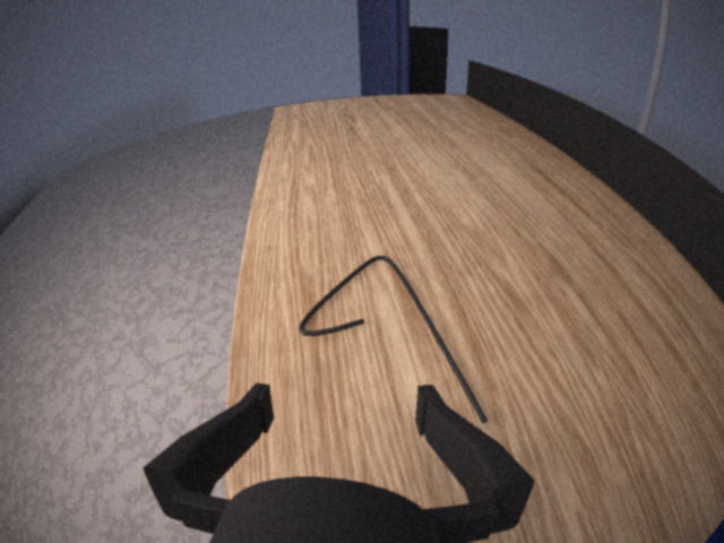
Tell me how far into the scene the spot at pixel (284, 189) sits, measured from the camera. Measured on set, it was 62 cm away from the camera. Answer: No need to estimate: it's 62 cm.
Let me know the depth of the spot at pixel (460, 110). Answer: That's 103.9 cm.
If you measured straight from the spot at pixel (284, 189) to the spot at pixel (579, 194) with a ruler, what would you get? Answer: 64.7 cm
